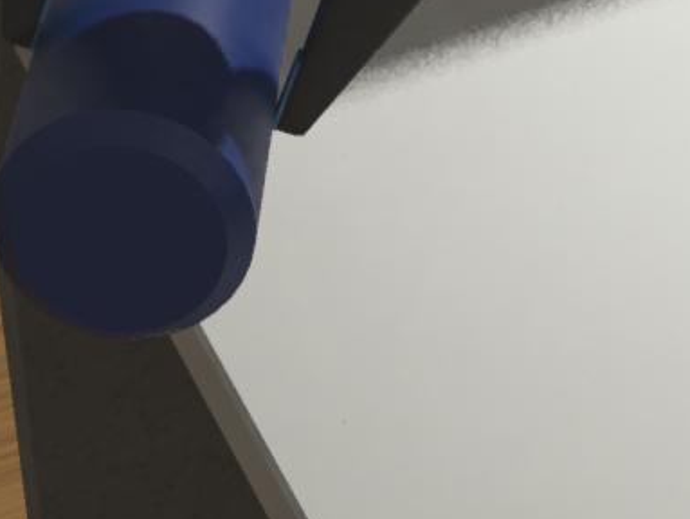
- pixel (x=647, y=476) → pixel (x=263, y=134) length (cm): 17.3
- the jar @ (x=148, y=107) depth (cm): 69.9
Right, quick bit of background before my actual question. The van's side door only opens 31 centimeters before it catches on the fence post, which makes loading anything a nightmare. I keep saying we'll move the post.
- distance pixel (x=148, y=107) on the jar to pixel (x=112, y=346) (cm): 42.5
